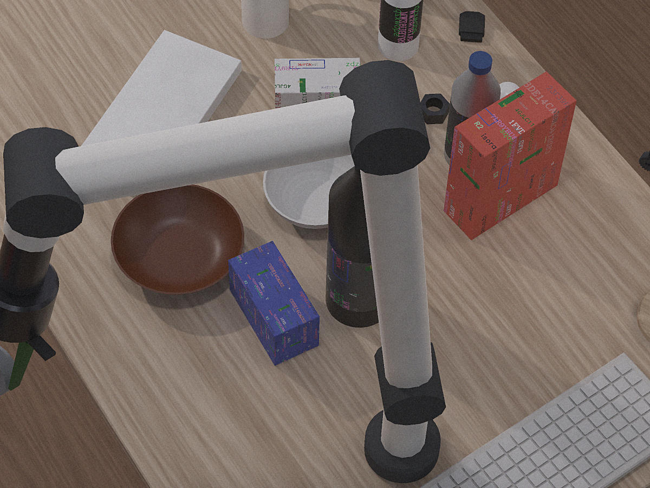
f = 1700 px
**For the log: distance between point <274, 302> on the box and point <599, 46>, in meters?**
1.72 m

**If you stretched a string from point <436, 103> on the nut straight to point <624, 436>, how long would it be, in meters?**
0.57 m

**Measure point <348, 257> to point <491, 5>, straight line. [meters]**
1.75 m

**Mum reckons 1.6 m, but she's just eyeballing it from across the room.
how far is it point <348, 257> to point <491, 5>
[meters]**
1.75 m

